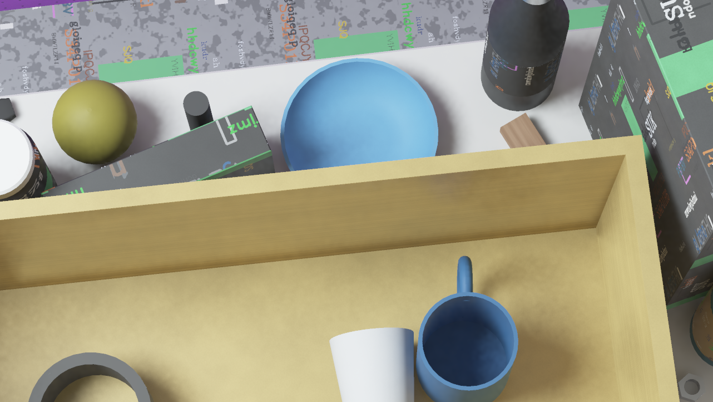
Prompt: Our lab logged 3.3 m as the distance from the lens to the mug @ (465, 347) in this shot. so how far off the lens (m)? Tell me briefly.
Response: The mug @ (465, 347) sits 3.3 m from the camera.

